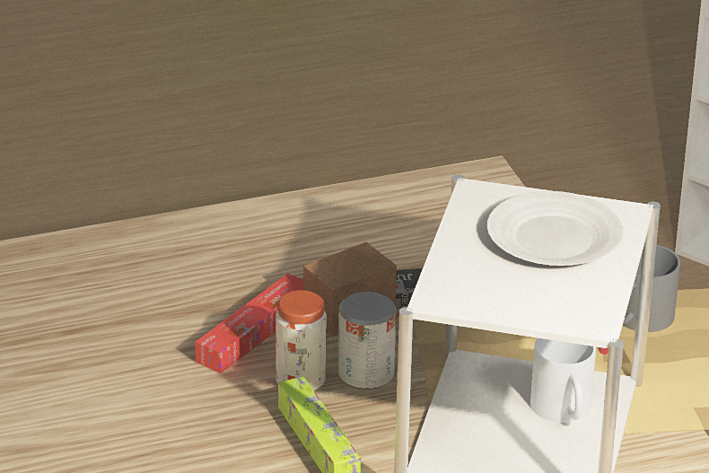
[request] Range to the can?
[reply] 11 feet
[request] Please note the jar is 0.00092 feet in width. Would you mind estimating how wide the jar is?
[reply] It looks closer to 0.2 feet, so I'd double-check that 0.00092 feet.
